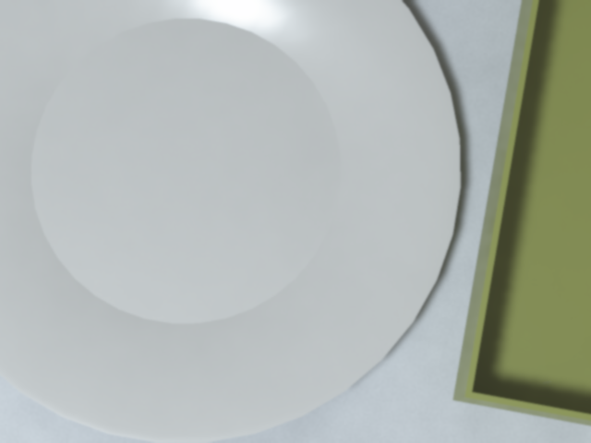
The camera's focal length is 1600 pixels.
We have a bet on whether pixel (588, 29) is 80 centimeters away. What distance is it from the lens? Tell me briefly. The depth is 59.7 centimeters.
